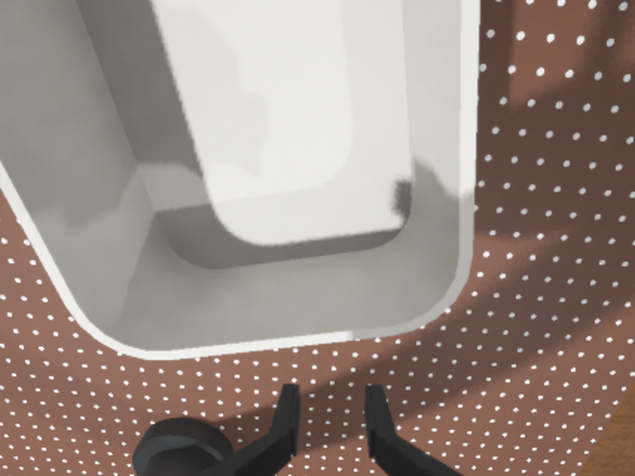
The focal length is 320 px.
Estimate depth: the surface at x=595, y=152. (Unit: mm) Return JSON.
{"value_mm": 195}

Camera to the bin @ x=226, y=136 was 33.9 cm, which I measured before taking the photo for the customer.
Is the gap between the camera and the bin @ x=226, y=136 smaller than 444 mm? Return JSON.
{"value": true}

